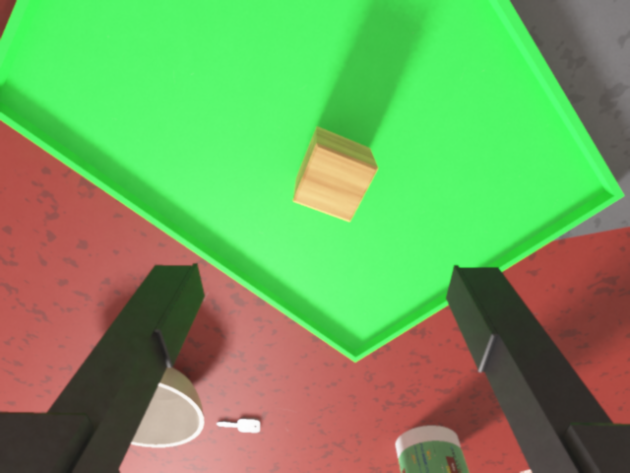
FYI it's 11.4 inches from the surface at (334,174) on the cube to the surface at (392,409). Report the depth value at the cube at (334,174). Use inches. 7
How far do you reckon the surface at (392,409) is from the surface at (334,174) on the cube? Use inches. 11.4
